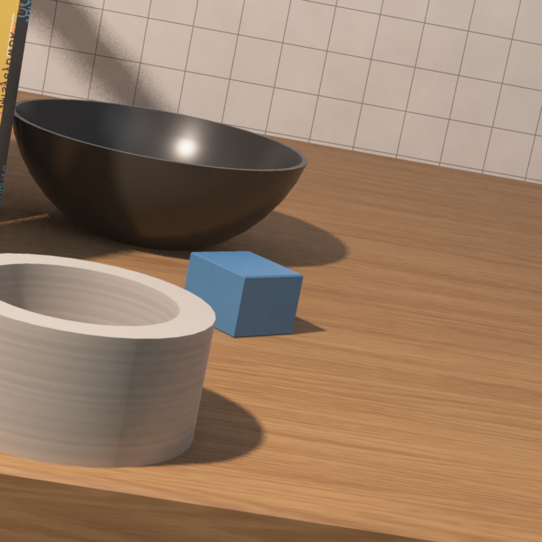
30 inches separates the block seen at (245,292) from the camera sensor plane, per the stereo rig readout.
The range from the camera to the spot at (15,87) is 34.5 inches.
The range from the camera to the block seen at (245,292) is 30 inches.
